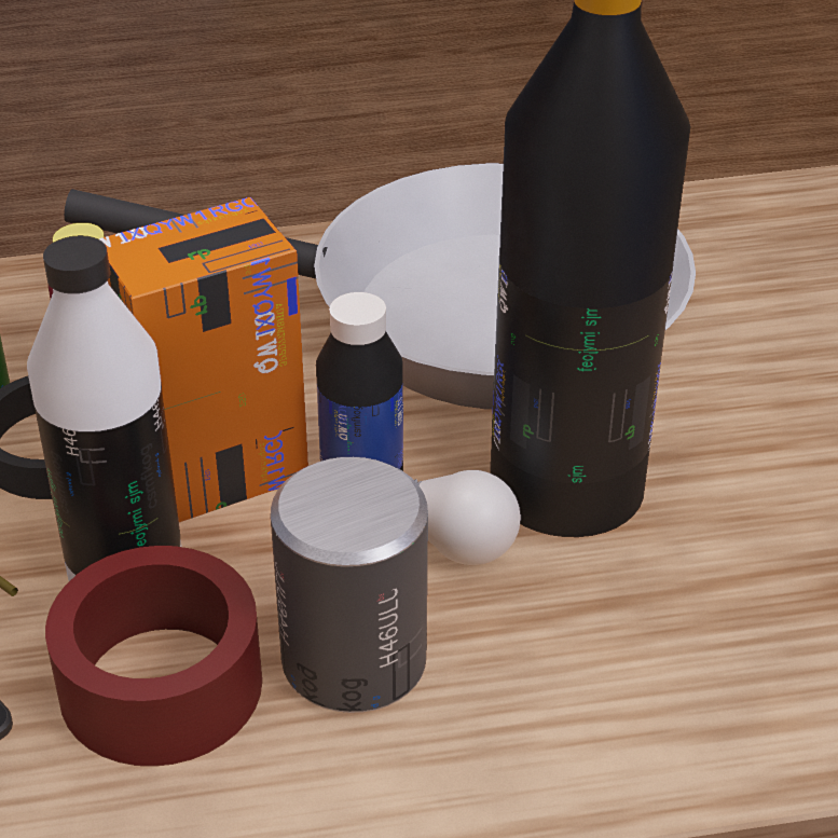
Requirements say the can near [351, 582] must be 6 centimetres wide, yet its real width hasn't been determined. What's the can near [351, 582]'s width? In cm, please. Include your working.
Depth ≈ 74.8 cm
Opposite edges: (275, 585), (426, 585)
Size in the image = 426 - 275 = 151 px
Focal length ≈ 1590 px
Actual size = depth · size in the image / focal length = 74.8 · 151 / 1590 = 7.1 cm
